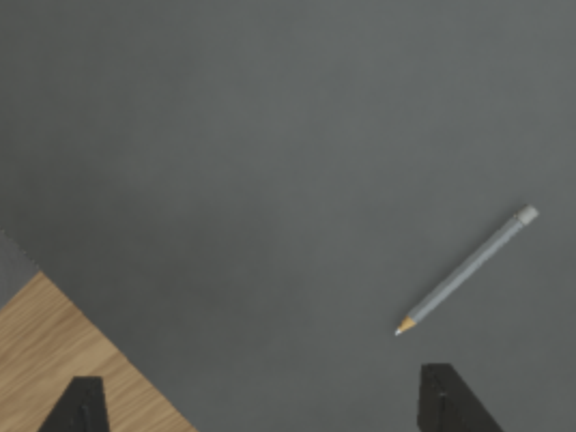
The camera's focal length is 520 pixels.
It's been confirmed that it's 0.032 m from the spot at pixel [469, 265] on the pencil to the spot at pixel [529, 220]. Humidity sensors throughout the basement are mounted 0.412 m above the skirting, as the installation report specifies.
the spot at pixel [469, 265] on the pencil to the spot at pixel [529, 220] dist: 0.032 m
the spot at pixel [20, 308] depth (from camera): 0.84 m
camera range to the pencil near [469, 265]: 0.243 m
